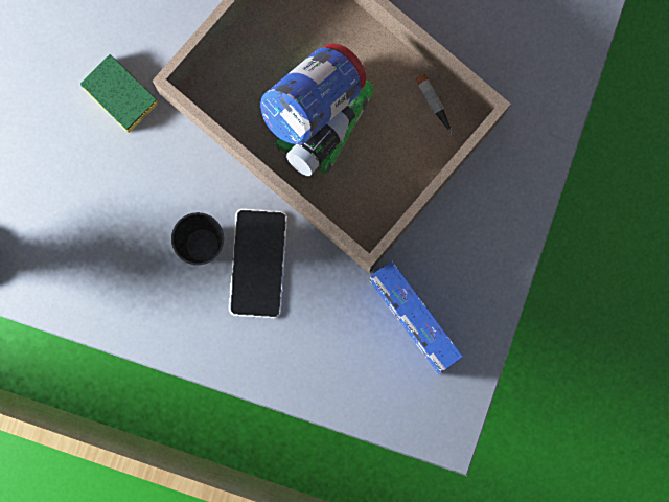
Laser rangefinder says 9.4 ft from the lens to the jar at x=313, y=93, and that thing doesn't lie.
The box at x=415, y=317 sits 9.7 ft from the camera.
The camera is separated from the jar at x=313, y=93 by 9.4 ft.
